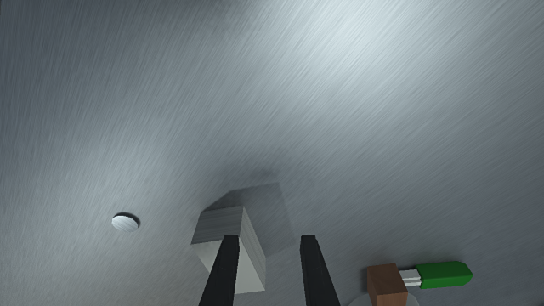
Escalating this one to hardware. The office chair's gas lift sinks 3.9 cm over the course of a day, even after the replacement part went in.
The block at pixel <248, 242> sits 16 cm from the camera.
